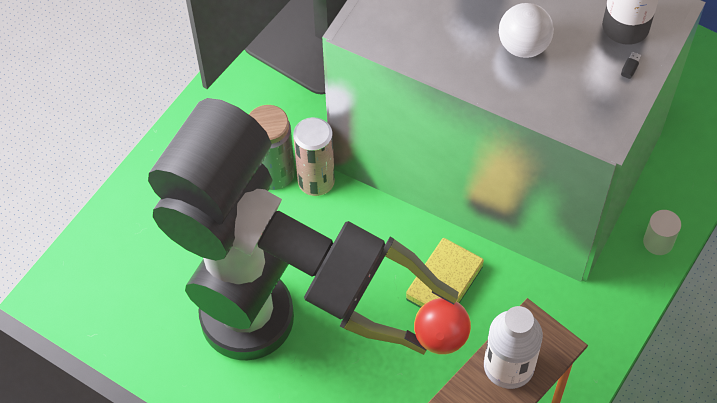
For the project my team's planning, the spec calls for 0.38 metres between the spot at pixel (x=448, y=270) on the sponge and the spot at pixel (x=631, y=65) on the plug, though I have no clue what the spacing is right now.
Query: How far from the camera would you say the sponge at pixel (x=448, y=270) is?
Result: 1.87 metres
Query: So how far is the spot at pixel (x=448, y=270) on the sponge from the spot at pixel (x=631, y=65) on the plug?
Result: 0.39 metres
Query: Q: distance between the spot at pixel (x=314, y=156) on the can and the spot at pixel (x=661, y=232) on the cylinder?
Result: 0.49 metres
